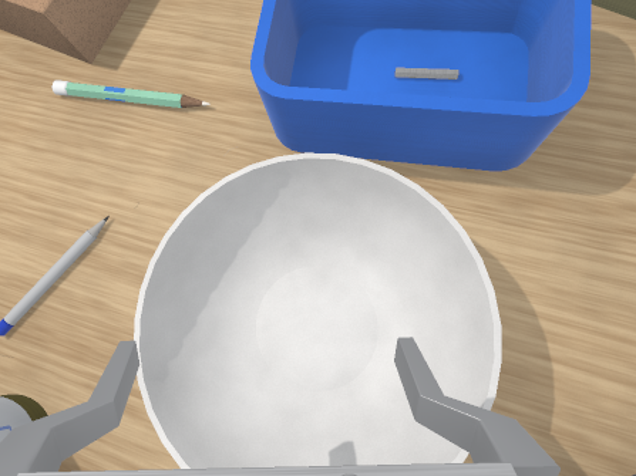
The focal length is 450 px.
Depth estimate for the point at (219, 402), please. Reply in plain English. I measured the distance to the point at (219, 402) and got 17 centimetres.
The camera depth at the point at (219, 402) is 17 centimetres.
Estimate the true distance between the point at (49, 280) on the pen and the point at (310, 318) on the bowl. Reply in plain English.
As the crow flies, the point at (49, 280) on the pen to the point at (310, 318) on the bowl is 12.1 centimetres.
